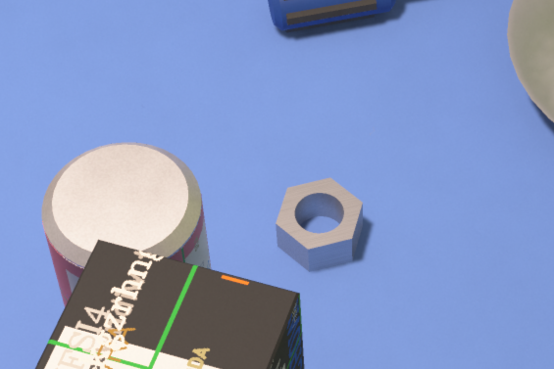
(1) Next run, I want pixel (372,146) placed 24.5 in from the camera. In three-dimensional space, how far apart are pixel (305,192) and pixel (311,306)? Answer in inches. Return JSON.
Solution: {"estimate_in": 1.9}
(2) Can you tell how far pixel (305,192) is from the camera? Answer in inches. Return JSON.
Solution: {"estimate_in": 28.4}
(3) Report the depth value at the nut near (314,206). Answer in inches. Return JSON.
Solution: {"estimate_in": 28.7}
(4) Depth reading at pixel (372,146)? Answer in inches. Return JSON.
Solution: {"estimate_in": 29.7}
